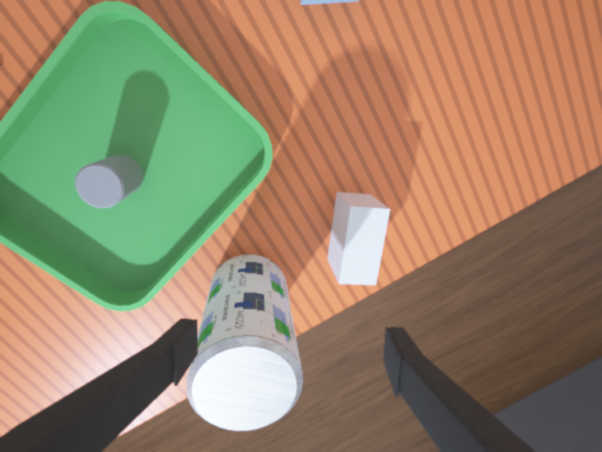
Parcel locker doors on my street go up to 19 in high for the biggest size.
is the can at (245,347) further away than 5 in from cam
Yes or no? Yes
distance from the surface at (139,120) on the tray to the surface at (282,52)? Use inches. 4.5
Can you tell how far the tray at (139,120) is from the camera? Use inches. 10.2
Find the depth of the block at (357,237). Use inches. 10.3
